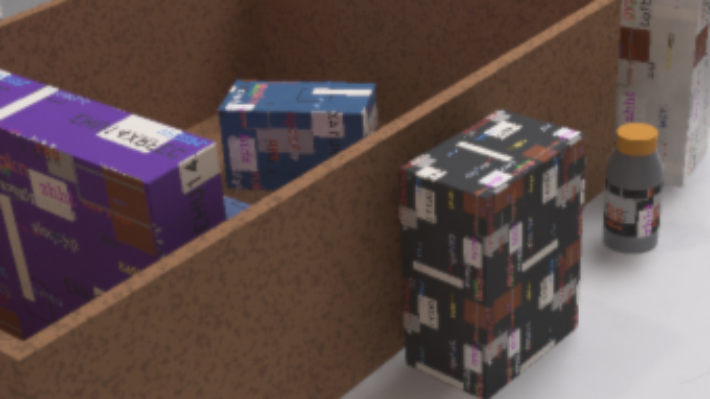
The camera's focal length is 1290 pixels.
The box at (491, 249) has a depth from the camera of 0.801 meters.
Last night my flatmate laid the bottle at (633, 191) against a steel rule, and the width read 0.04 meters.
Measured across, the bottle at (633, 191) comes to 0.04 meters.
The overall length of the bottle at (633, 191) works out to 0.101 meters.
